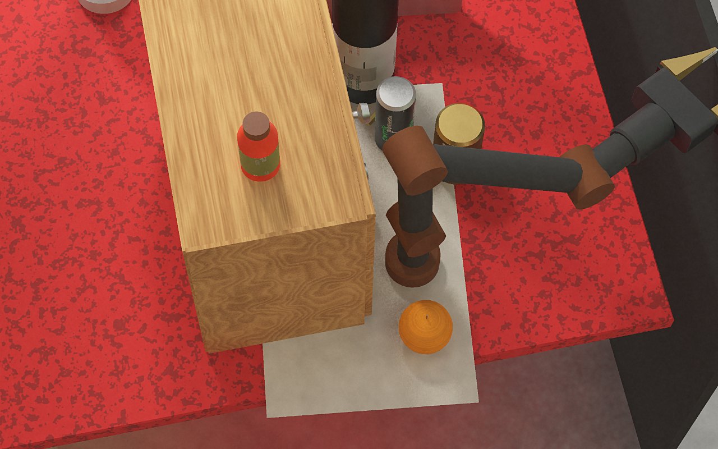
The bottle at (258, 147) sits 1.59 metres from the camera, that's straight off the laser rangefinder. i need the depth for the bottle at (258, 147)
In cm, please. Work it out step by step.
Distance from the camera = 159.0 cm (from the question)
Answer: 159.0 cm
